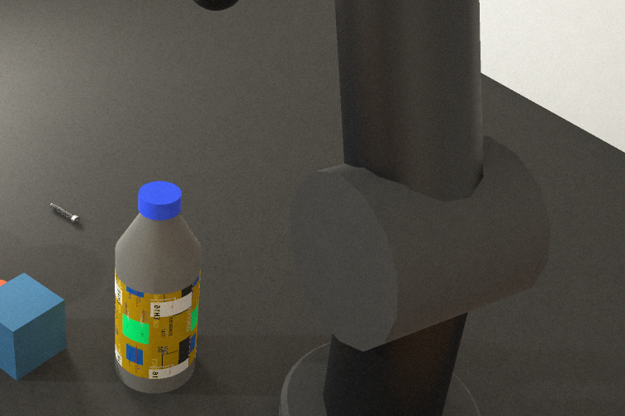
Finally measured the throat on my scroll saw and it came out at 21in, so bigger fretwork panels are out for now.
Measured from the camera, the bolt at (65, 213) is 32.4in away.
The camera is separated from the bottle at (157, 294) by 23.3in.
